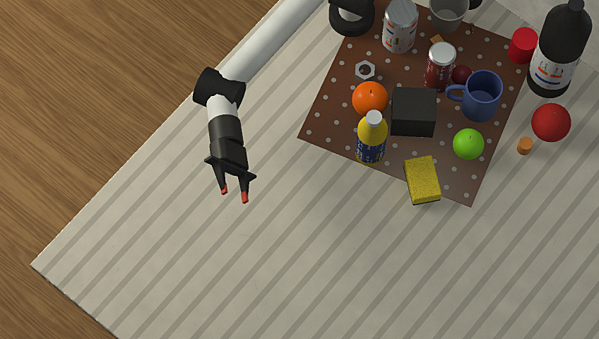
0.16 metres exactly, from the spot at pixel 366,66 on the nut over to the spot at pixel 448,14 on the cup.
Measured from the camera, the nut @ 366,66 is 2.15 metres away.
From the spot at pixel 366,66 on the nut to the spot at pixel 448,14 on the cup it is 0.16 metres.
